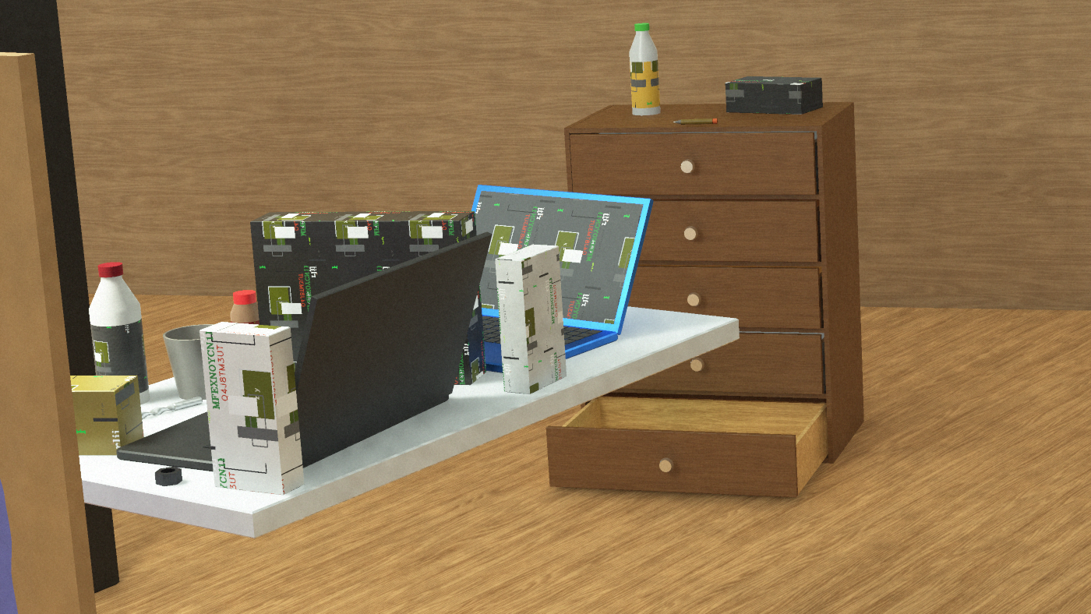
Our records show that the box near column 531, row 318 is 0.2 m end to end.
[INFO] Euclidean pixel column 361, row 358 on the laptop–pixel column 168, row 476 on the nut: 0.3 m.
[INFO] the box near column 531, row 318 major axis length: 0.2 m.
